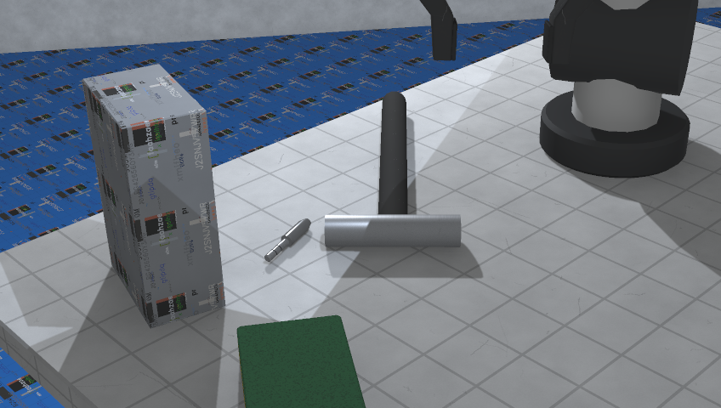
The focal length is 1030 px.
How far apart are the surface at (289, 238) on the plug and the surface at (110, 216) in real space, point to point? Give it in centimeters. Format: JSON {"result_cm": 14.7}
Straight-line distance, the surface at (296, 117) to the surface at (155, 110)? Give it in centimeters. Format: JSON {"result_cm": 250}
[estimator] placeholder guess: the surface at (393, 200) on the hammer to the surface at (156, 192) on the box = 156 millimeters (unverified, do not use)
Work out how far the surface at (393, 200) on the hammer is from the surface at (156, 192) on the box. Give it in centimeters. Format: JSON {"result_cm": 22.9}
